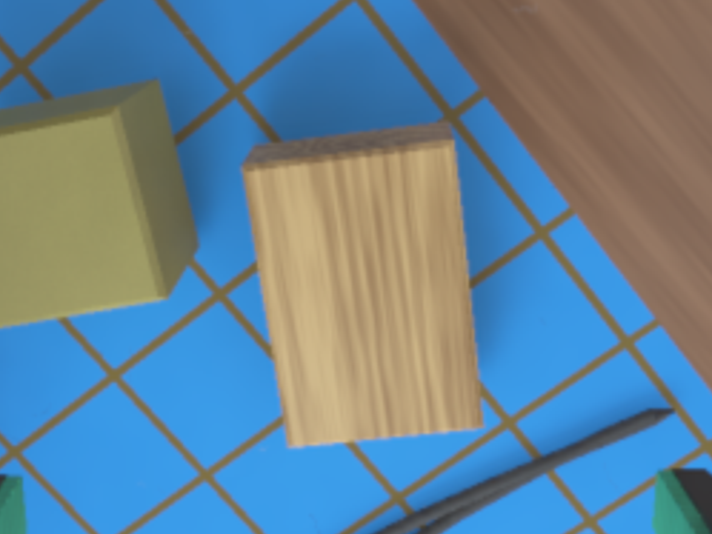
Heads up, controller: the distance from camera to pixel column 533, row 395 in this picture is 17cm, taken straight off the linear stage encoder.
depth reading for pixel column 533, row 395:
17cm
